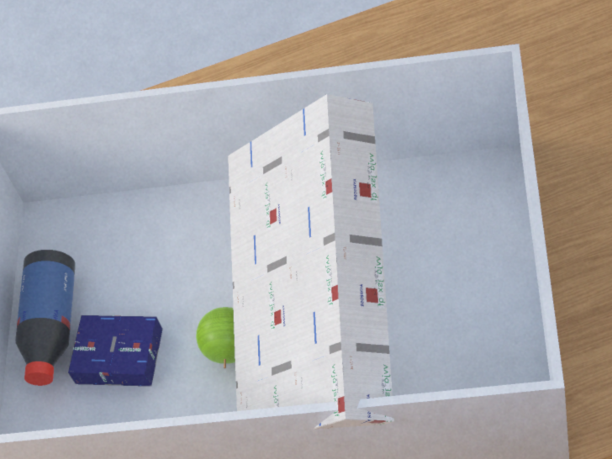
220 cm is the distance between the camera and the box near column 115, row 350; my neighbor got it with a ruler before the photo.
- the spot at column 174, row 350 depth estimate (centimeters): 223
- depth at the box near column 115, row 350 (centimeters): 220
